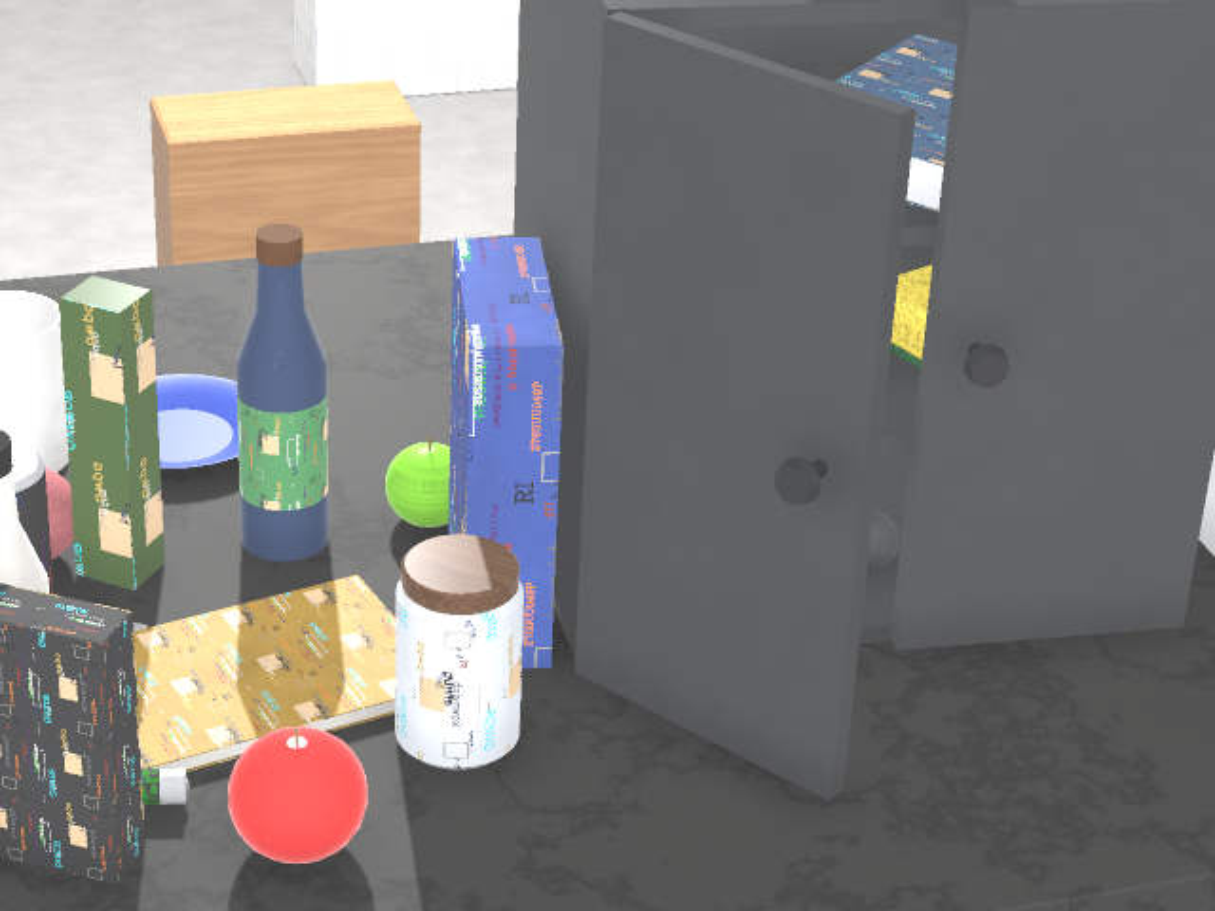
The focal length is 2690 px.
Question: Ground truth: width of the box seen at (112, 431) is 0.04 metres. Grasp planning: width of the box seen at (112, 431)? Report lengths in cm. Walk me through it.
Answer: True size ≈ 4.0 cm (from the question)
No estimate is needed, so the answer is 4.0 cm.
